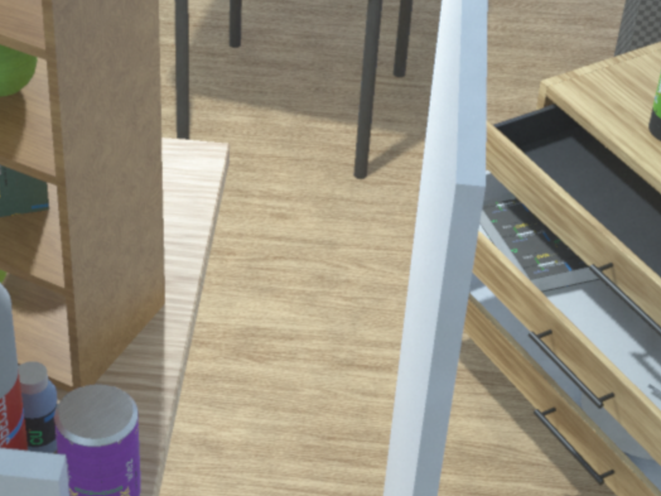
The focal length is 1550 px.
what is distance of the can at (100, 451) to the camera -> 135 cm.
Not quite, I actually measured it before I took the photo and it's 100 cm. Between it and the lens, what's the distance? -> 100 cm.
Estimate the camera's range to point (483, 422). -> 199 cm.
